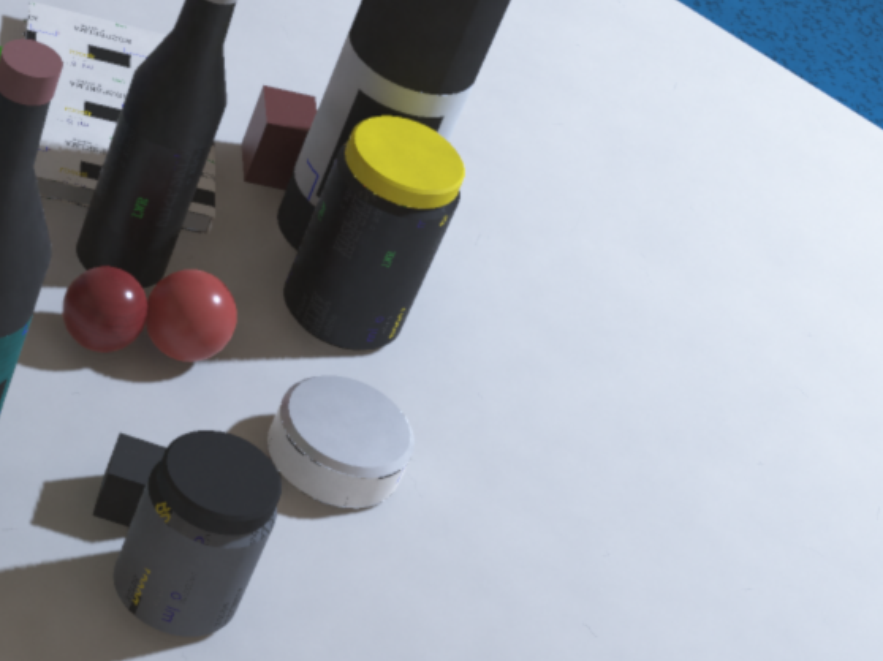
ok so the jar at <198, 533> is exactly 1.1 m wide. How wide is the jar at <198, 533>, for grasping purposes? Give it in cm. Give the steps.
1.1 m can't be right, so I'll go by the picture.
Depth ≈ 125.3 cm
Opposite edges: (136, 508), (258, 557)
Apparent span = √((258 - 136)² + (557 - 508)²) = 131 px
Focal length ≈ 2360 px
Actual span = depth × apparent span / focal length = 125.3 × 131 / 2360 = 7.0 cm
